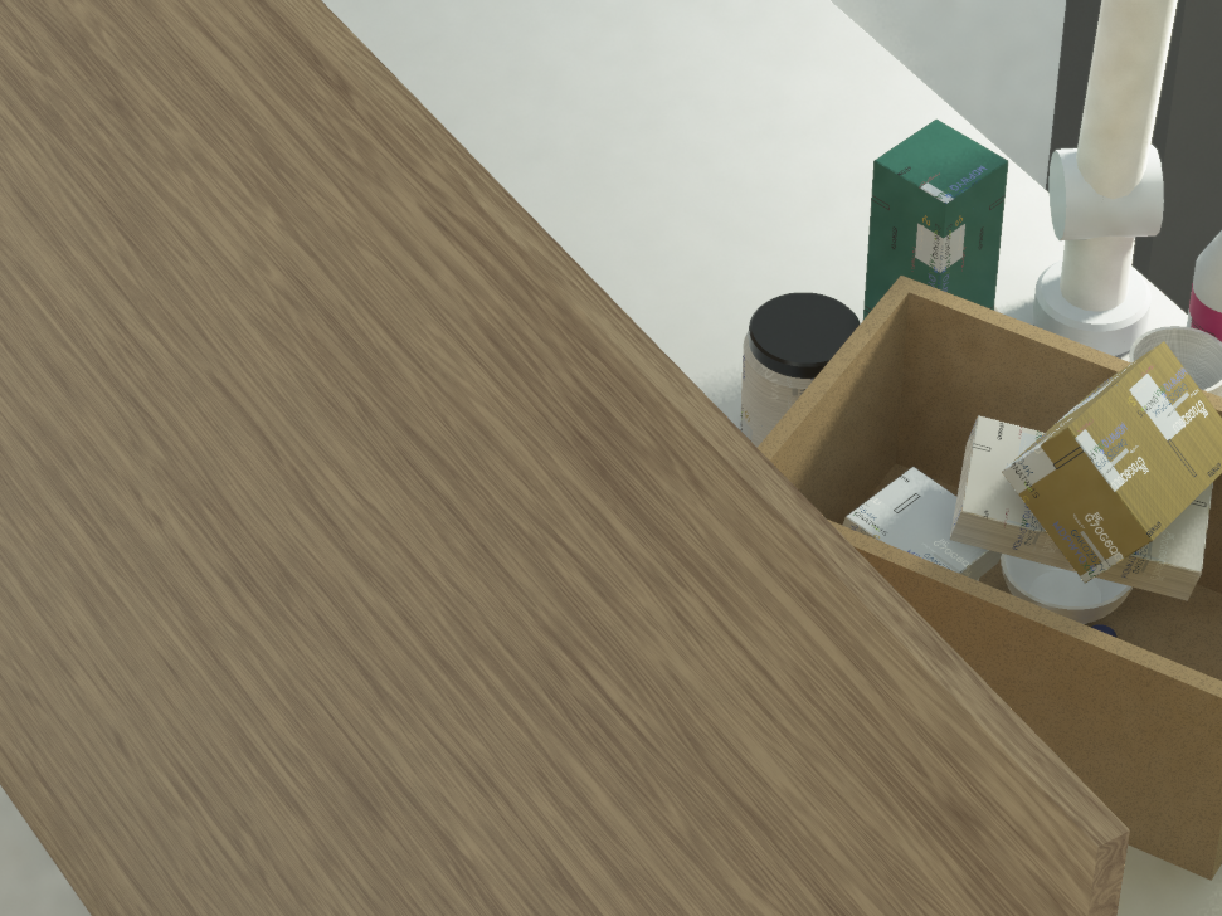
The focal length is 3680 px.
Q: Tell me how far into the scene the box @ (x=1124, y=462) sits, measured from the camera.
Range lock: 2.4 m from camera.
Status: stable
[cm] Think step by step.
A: Distance ≈ 240.0 cm (your figure)
No estimate is needed, so the answer is 240.0 cm.
